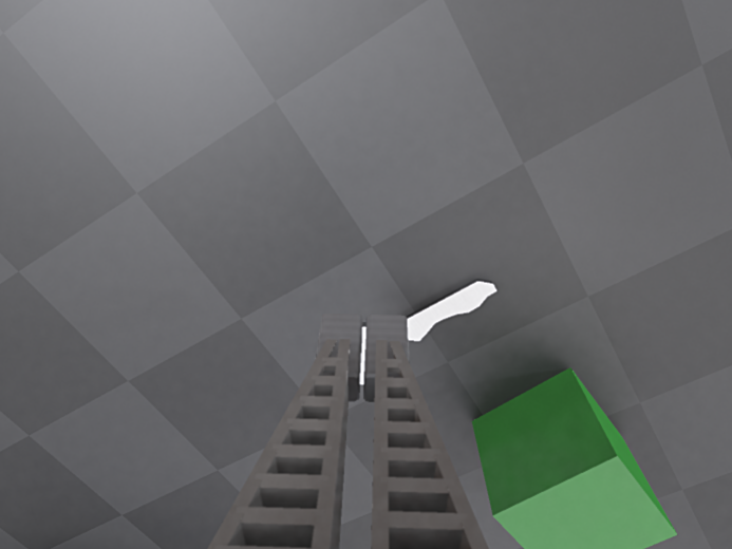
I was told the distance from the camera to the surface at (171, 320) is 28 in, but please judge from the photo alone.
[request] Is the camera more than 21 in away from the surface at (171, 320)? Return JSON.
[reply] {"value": false}
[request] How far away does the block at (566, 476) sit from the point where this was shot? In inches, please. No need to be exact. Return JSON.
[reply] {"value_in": 5}
